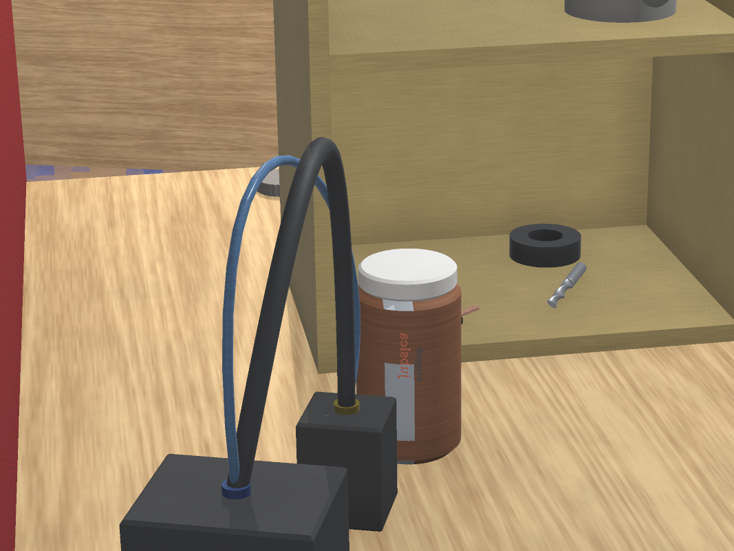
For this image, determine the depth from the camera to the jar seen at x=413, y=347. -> I'd estimate 1260 millimetres.
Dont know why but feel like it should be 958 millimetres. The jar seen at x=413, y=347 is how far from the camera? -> I'd estimate 1260 millimetres.
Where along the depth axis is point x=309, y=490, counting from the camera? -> Roughly 946 millimetres from the viewpoint.
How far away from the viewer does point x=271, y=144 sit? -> About 4093 millimetres.
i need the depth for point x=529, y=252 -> 1621 millimetres, roughly.
